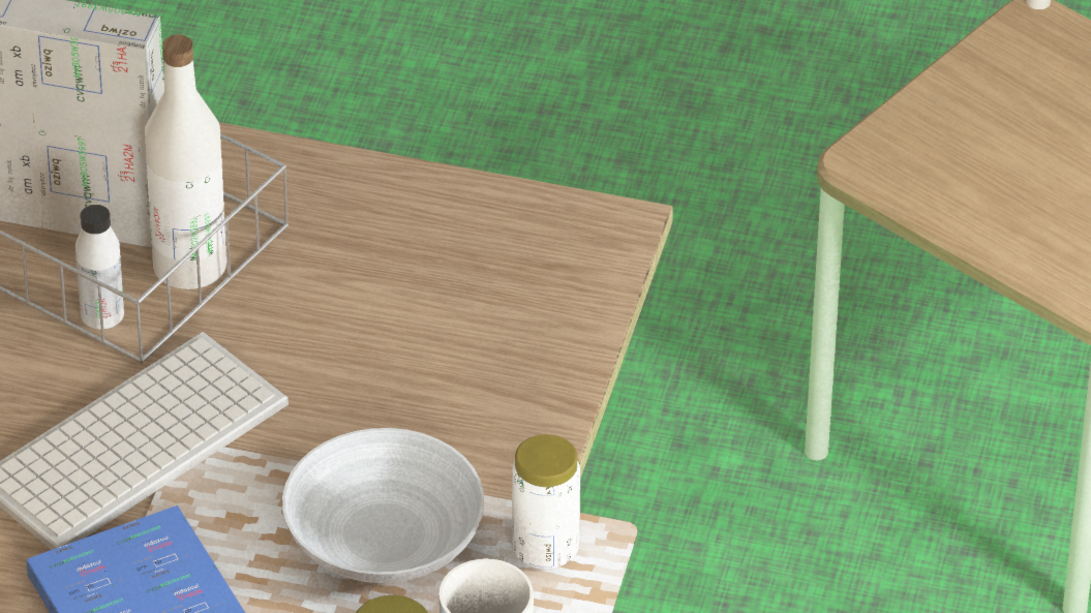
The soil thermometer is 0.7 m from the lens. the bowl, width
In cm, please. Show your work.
Depth ≈ 494.9 cm
Edges: (282, 505), (483, 505)
Apparent size = 483 − 282 = 201 px
Focal length ≈ 5090 px
Actual size = depth × apparent size / focal length = 494.9 × 201 / 5090 = 19.5 cm
